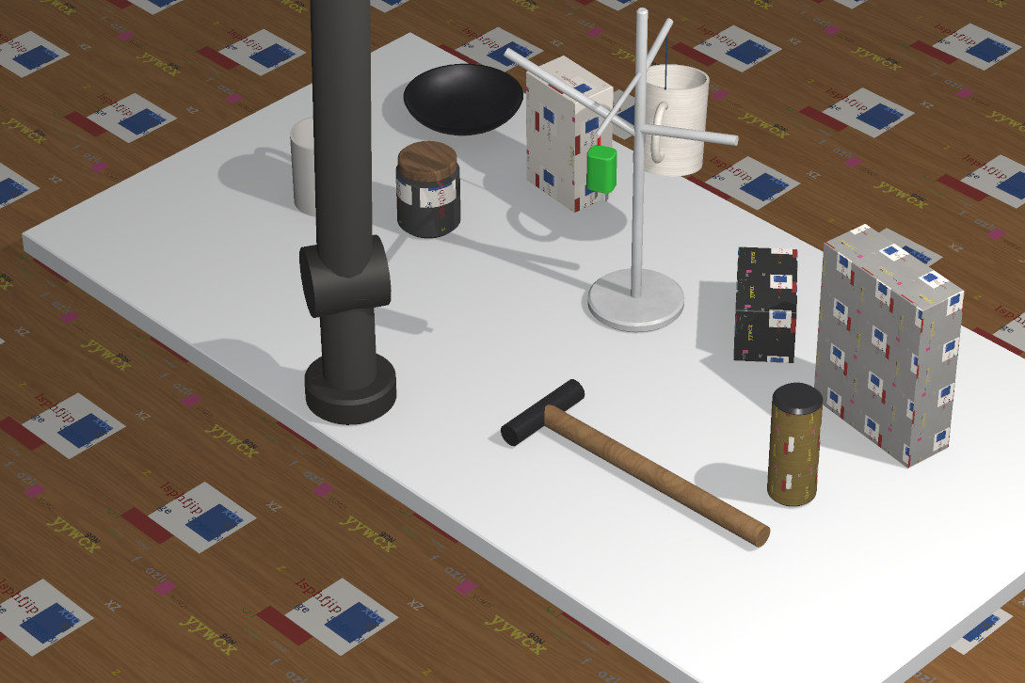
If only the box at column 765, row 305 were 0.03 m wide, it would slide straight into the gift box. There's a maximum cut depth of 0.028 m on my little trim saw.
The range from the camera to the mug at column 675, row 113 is 3.42 m.
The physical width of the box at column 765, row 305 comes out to 0.07 m.
